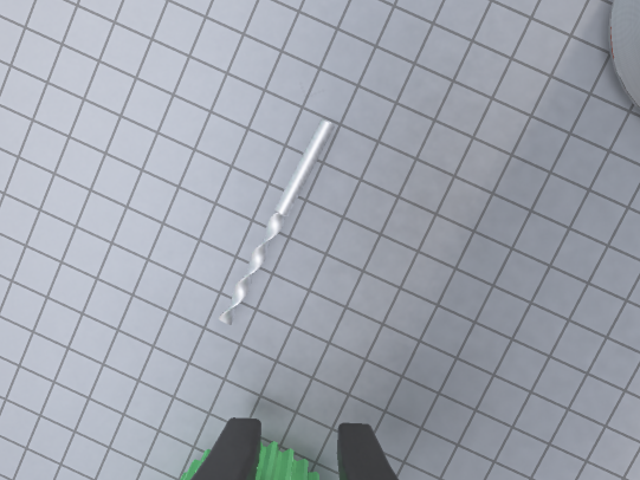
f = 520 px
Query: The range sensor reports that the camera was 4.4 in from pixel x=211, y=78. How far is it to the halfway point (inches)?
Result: That comes to 2.2 in.
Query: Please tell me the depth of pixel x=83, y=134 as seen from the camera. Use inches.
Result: The depth is 4.5 in.
